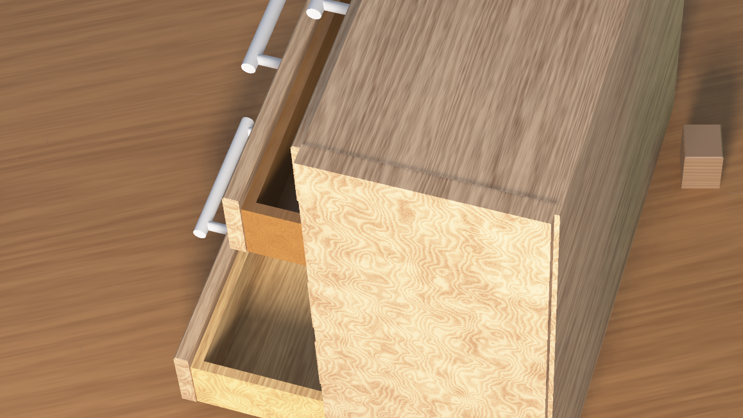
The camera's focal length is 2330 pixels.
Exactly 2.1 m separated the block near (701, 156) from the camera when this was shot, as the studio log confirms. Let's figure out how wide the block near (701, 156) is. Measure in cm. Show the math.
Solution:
Depth = 210.0 cm (your figure)
Edges: (679, 156), (722, 156)
Apparent span = 722 - 679 = 43 px
Physical span = depth × apparent span / focal length = 210.0 × 43 / 2330 = 3.9 cm
